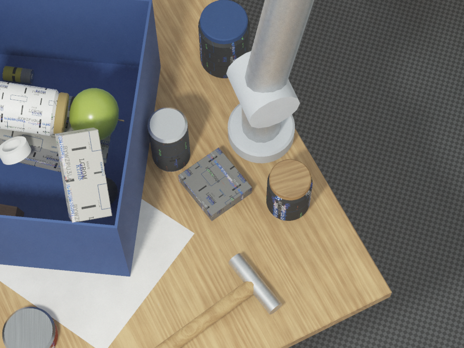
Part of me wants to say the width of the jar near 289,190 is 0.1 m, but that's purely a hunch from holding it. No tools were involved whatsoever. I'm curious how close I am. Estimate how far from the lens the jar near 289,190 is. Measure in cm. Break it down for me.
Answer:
True span ≈ 7.2 cm
Edge pixels: (267, 187), (311, 192)
Span in pixels = √((311 - 267)² + (192 - 187)²) = 44 px
Focal length ≈ 1120 px
Distance from the camera = focal length × true span / span in pixels = 1120 × 7.2 / 44 = 183.3 cm
